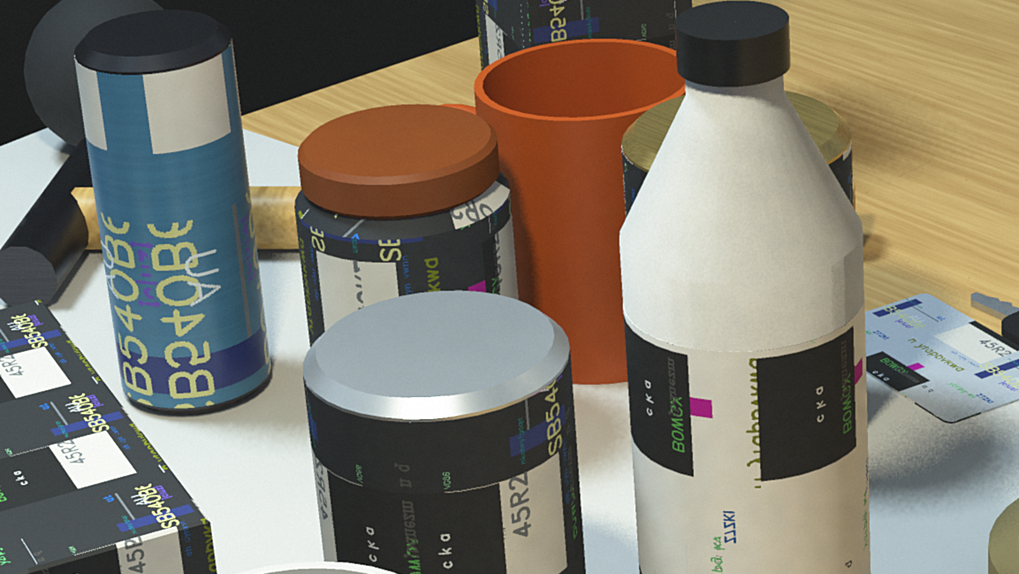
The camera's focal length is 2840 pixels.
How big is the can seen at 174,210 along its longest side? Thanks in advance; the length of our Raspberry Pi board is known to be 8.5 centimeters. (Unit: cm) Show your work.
Depth ≈ 97.7 cm
Opposite edges: (148, 12), (205, 413)
Apparent span = √((205 - 148)² + (413 - 12)²) = 405 px
Physical span = depth · apparent span / focal length = 97.7 · 405 / 2840 = 13.9 cm
